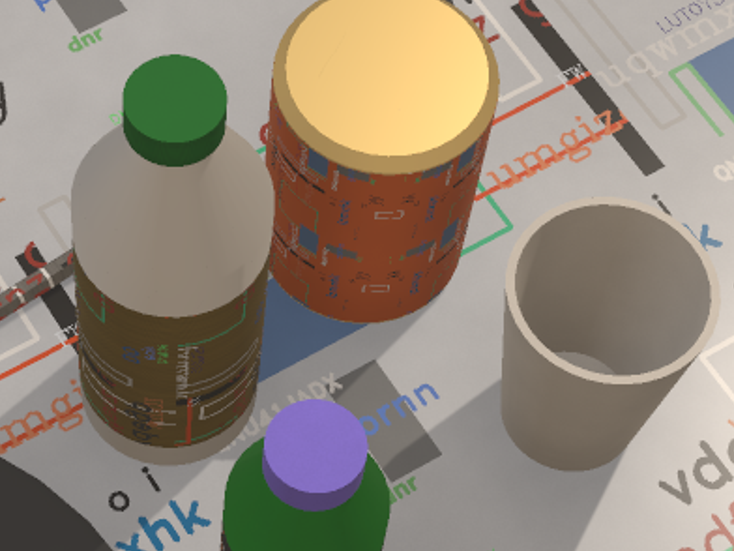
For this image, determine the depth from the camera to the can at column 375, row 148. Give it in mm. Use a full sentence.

The can at column 375, row 148 has a depth from the camera of 753 mm.

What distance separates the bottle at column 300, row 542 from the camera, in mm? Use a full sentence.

Relative to the camera, the bottle at column 300, row 542 sits at a depth of 698 mm.

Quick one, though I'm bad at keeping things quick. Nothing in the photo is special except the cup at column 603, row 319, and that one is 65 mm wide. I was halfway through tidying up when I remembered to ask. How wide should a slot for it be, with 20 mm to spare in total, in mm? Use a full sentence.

That comes to 85 mm.

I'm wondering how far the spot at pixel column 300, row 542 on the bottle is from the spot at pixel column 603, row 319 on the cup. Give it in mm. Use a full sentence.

As the crow flies, the spot at pixel column 603, row 319 on the cup to the spot at pixel column 300, row 542 on the bottle is 181 mm.

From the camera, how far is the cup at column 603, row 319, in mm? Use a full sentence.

The depth at the cup at column 603, row 319 is 823 mm.

